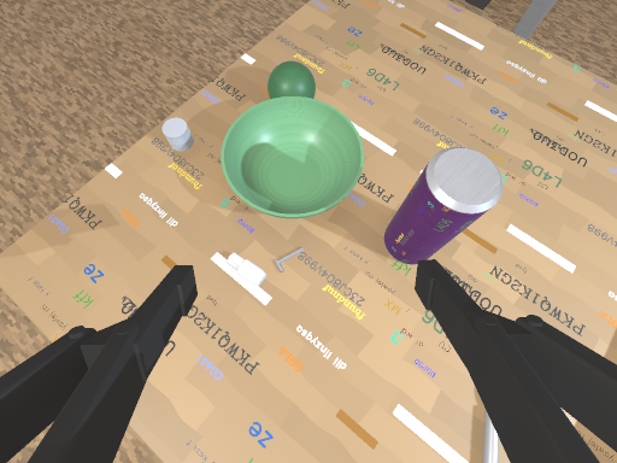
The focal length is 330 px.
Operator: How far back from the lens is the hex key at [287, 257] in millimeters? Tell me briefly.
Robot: Close to 336 millimeters.
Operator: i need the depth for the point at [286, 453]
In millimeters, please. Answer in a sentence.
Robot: The camera is 277 millimeters from the point at [286, 453].
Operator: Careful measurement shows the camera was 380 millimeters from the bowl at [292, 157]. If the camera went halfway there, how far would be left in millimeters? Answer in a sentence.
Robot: That comes to 190 millimeters.
